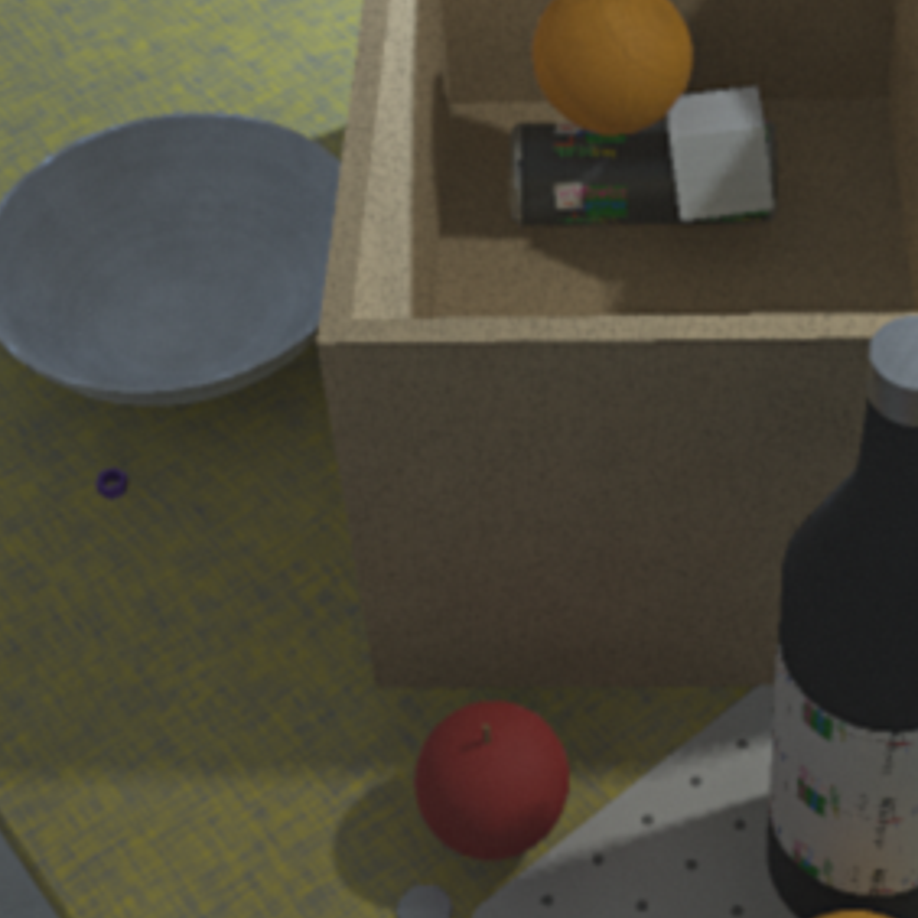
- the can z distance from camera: 1.09 meters
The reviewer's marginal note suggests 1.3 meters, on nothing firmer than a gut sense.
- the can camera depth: 1.09 meters
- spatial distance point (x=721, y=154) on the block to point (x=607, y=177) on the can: 0.08 meters
